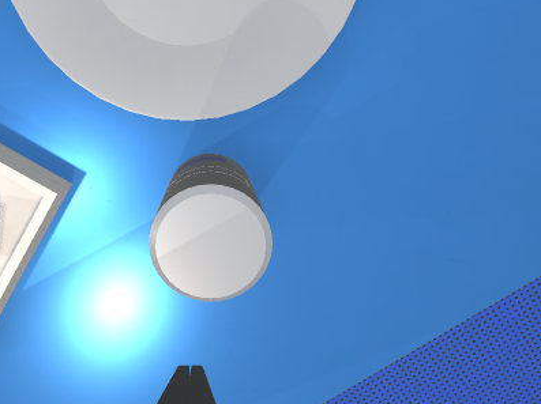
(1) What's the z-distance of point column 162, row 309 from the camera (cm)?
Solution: 37.3 cm.
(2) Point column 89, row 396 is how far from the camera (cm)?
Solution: 38.5 cm.
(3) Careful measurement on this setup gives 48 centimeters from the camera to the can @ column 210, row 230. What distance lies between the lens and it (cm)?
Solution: 48 cm.
